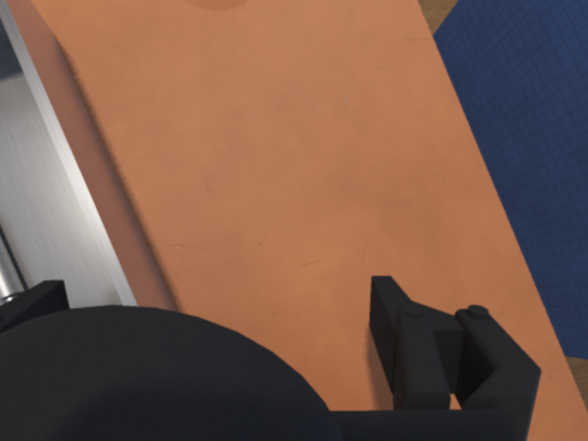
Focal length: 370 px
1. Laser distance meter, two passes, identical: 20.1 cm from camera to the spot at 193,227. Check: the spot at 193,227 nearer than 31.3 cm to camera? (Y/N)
Y
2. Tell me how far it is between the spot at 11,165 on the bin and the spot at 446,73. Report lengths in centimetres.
26.1 cm
